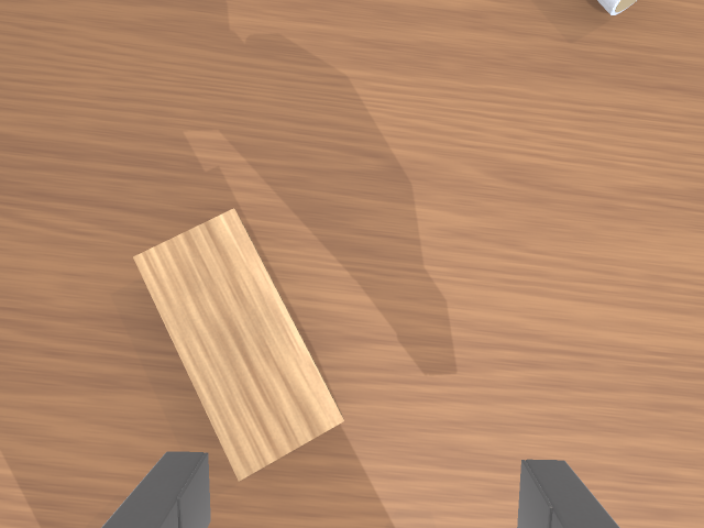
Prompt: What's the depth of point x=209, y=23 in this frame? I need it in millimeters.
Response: 177 mm

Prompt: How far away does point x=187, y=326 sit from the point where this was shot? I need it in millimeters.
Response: 136 mm

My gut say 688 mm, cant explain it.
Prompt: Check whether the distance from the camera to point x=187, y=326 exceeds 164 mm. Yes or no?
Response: no

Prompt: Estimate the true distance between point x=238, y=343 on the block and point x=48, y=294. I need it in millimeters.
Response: 68 mm

